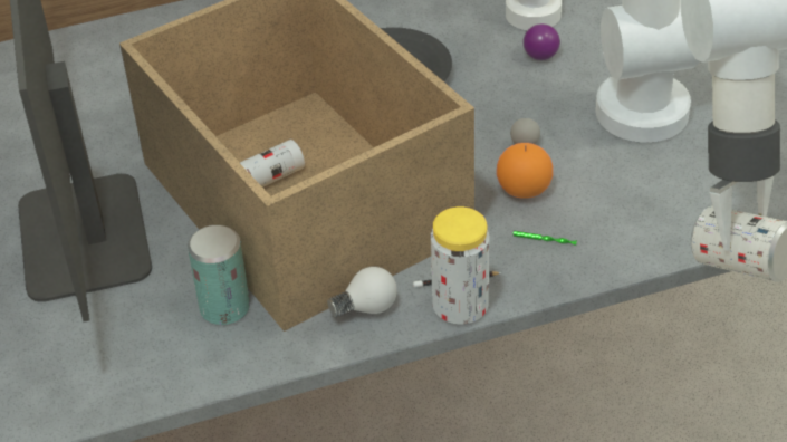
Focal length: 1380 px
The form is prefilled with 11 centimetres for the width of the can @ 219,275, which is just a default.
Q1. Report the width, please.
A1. 6 centimetres

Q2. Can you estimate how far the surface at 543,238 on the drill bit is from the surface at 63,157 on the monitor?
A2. 64 centimetres

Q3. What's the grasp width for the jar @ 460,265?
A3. 7 centimetres

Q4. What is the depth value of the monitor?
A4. 174 centimetres

